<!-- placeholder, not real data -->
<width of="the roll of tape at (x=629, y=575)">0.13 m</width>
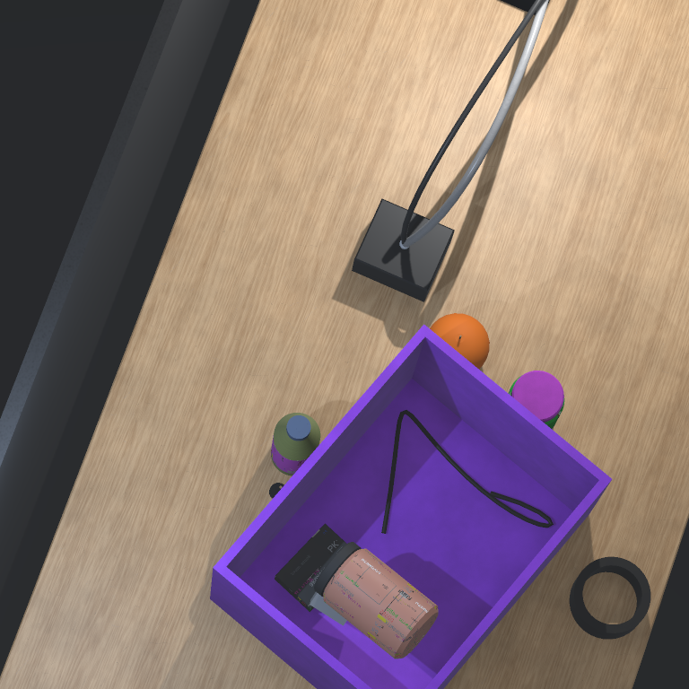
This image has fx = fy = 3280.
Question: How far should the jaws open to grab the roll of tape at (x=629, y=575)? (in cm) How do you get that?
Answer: Depth ~ 415.7 cm
Endpoints: (580, 573), (639, 622)
Span in pixels = sqrt((639 - 580)**2 + (622 - 573)**2) = 77 px
Actual span = depth * span in pixels / focal length = 415.7 * 77 / 3280 = 9.8 cm
